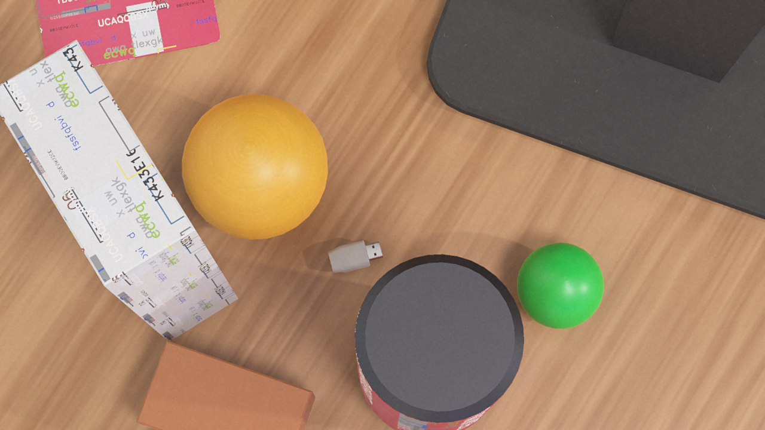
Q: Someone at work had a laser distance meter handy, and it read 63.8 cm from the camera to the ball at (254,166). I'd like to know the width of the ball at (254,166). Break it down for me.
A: Distance = 63.8 cm (as stated)
Edges: (190, 200), (318, 133)
Size in pixels = √((318 - 190)² + (200 - 133)²) = 144 px
Focal length ≈ 1460 px
Physical size = distance · size in pixels / focal length = 63.8 · 144 / 1460 = 6.3 cm
